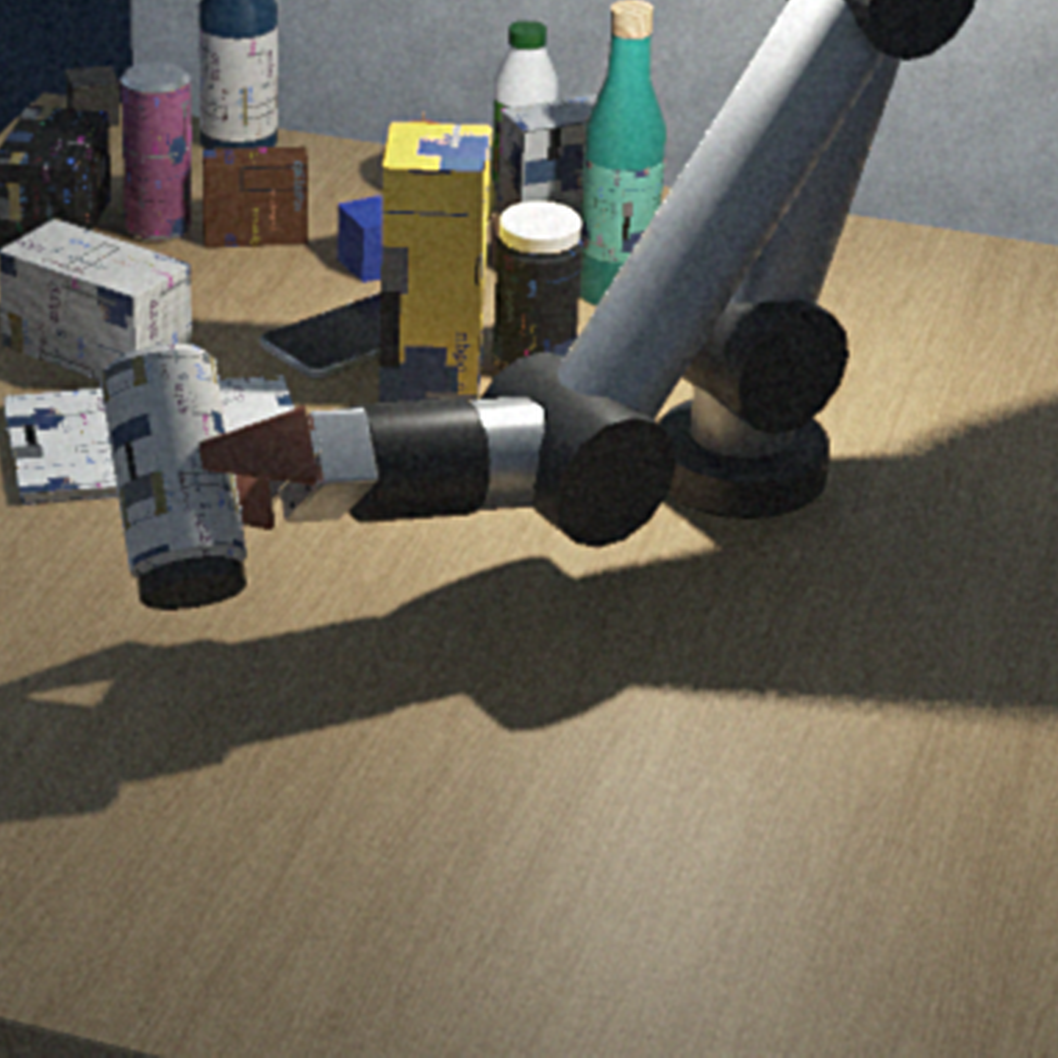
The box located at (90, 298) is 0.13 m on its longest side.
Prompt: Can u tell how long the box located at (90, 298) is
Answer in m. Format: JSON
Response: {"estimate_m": 0.13}

